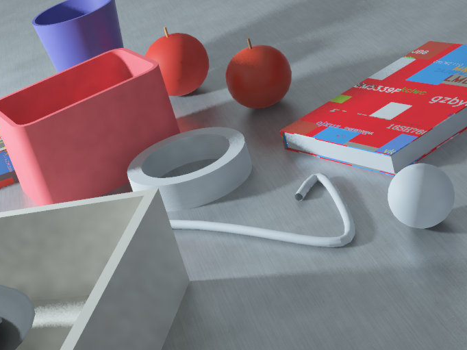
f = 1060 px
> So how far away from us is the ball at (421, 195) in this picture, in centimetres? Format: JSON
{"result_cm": 67.8}
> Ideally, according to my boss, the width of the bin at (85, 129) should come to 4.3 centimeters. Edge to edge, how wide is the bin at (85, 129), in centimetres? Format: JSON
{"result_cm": 15.2}
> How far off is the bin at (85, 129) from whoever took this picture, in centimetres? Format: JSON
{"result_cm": 88.9}
